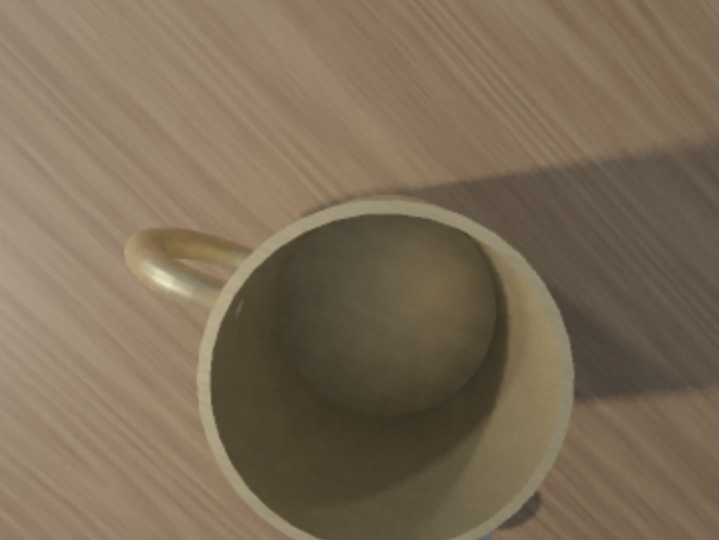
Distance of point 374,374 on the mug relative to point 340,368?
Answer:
The 3D distance between point 374,374 on the mug and point 340,368 comes to 1.4 cm.
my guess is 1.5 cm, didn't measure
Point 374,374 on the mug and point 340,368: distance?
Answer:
A straight line from point 374,374 on the mug to point 340,368 would be 1.4 cm long.
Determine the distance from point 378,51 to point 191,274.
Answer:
Point 378,51 and point 191,274 are 12.6 cm apart.
